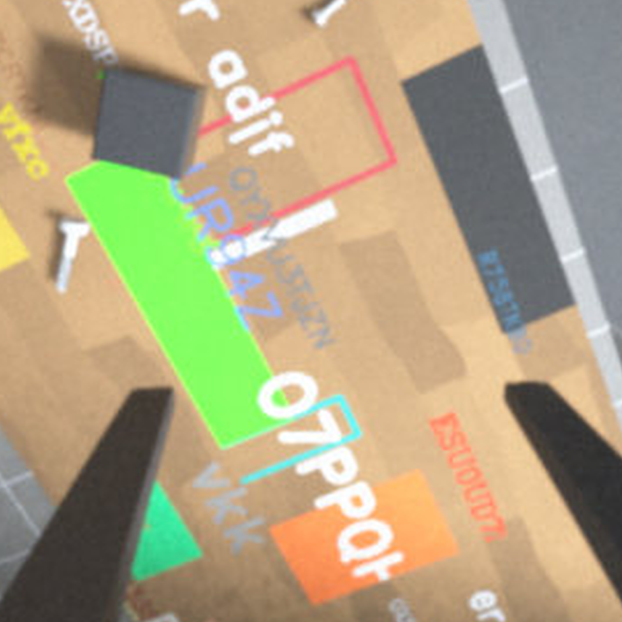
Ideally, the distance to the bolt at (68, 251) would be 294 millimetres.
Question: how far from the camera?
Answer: 218 millimetres

